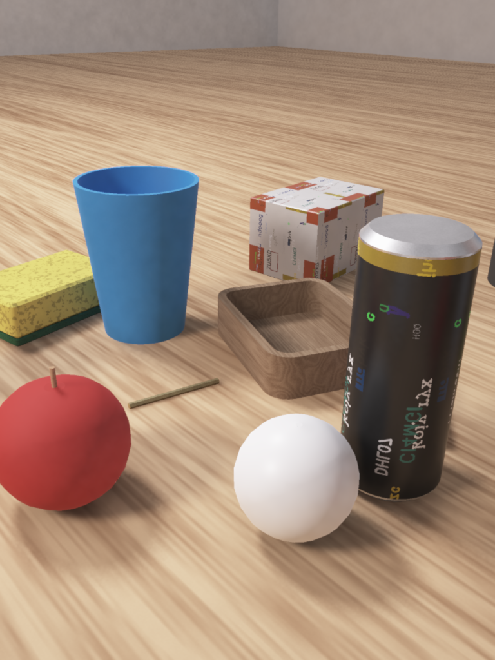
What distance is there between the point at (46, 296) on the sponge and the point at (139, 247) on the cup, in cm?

9 cm

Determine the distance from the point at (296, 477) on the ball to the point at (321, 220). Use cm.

31.7 cm

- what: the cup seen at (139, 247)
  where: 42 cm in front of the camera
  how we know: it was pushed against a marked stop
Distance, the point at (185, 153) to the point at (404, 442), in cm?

83.2 cm

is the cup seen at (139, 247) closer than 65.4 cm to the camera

yes

